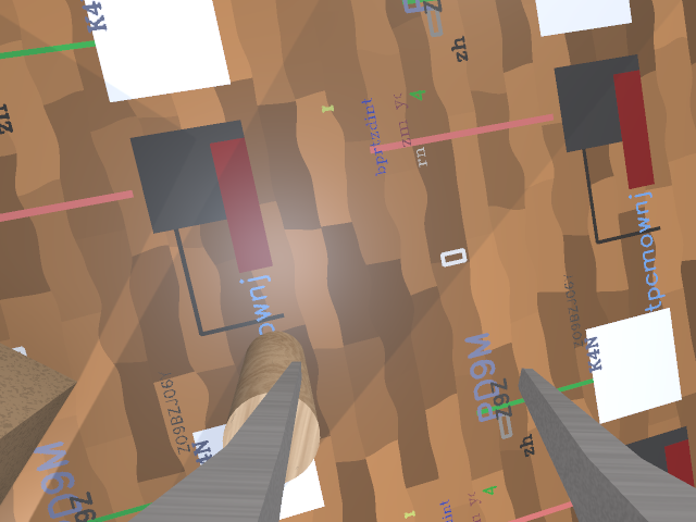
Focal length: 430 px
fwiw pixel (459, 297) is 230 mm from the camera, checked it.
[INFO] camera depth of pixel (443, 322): 229 mm
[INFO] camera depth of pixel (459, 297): 230 mm
